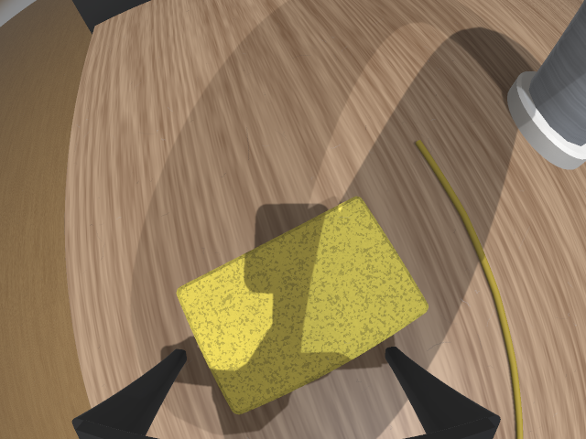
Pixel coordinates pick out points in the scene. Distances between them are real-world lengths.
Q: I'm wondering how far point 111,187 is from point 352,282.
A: approx 16 centimeters
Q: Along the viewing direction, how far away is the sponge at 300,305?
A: Maybe 11 centimeters.
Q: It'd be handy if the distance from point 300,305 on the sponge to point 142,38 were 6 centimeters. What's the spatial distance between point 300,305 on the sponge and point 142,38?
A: Looks like 29 centimeters.
